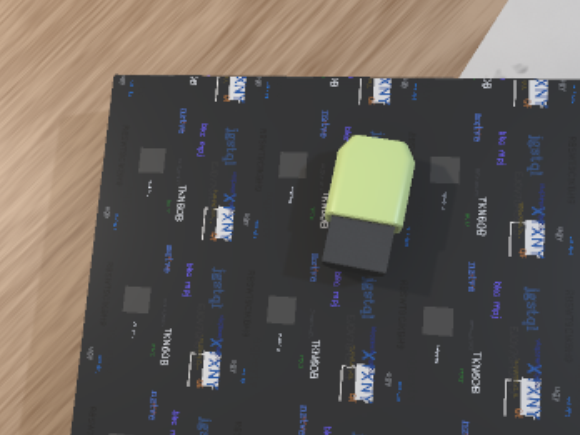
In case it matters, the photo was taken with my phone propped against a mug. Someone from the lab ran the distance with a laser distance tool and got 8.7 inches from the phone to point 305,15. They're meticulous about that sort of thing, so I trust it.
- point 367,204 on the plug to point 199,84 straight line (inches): 2.6
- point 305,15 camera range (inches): 8.7
